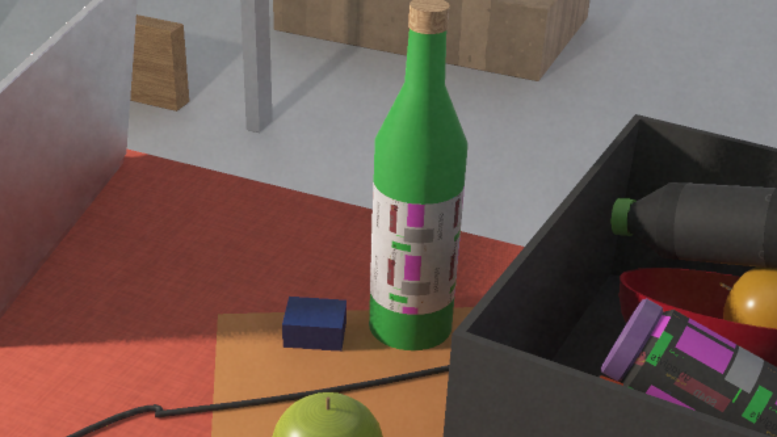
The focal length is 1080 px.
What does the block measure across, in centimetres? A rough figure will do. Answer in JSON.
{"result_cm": 6}
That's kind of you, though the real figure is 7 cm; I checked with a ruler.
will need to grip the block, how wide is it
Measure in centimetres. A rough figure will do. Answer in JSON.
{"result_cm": 7}
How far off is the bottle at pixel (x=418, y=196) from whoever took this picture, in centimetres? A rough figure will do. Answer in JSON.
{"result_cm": 110}
